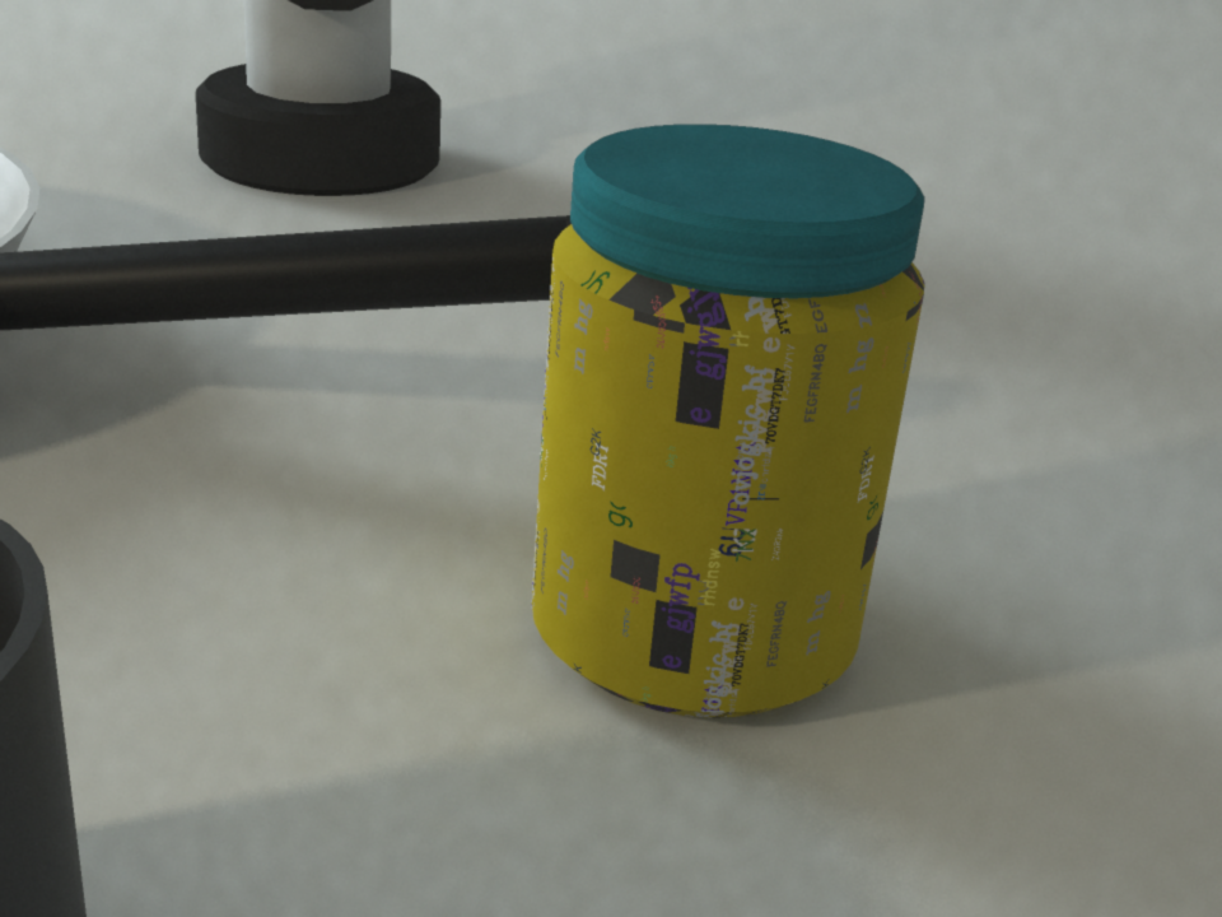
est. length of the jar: 13 cm.
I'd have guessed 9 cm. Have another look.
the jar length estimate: 13 cm.
